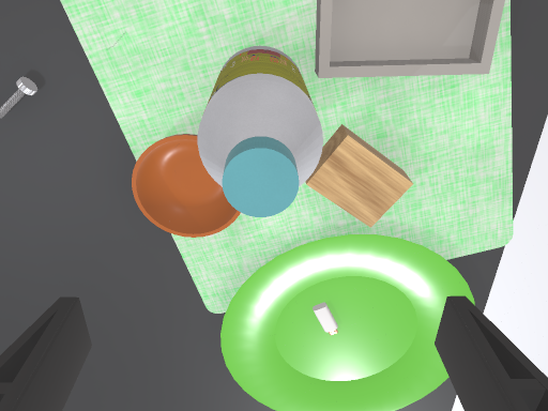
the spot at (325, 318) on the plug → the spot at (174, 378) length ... 171 millimeters
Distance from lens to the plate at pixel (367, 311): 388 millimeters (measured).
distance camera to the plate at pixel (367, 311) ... 388 millimeters
